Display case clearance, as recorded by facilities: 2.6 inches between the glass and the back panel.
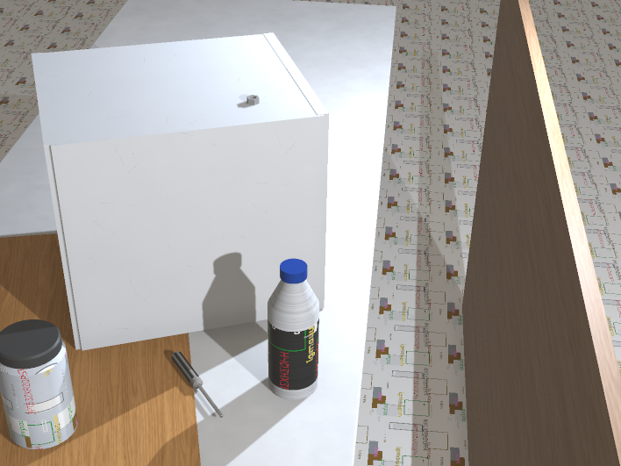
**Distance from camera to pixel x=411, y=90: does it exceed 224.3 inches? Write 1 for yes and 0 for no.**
0

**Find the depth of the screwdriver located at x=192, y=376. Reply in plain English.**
The screwdriver located at x=192, y=376 is at a depth of 44.2 inches.

